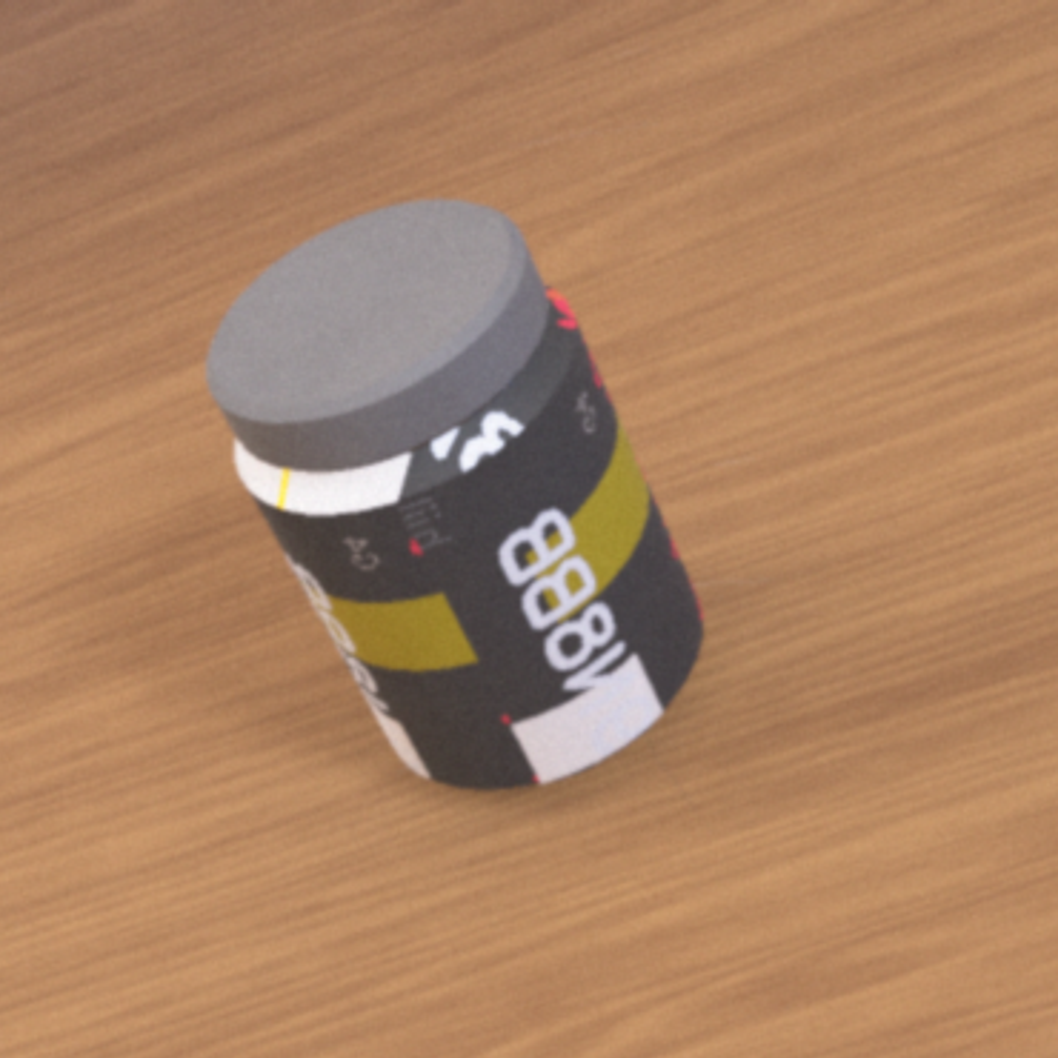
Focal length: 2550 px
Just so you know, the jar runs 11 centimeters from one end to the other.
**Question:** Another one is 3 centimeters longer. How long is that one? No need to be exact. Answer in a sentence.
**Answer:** That comes to 14 centimeters.

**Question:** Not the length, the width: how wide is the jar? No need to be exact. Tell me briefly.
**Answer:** 6 centimeters

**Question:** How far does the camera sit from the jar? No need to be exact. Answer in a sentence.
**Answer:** It's 44 centimeters away.

